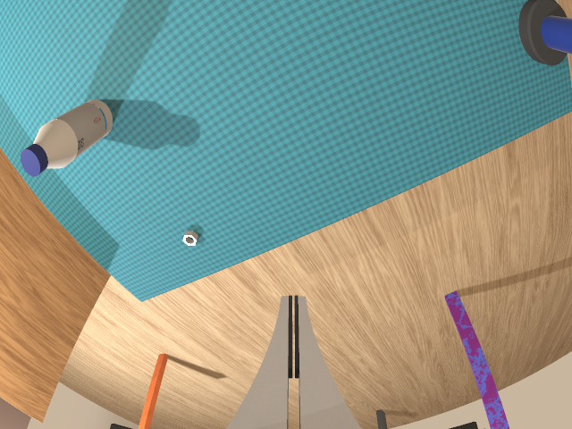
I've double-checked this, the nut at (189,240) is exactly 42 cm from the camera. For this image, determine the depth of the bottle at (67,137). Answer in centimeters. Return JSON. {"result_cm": 23.6}
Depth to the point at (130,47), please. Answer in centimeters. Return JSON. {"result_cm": 26.7}
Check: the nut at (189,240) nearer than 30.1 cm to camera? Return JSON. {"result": false}
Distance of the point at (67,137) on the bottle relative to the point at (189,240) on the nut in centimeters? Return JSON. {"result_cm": 23.3}
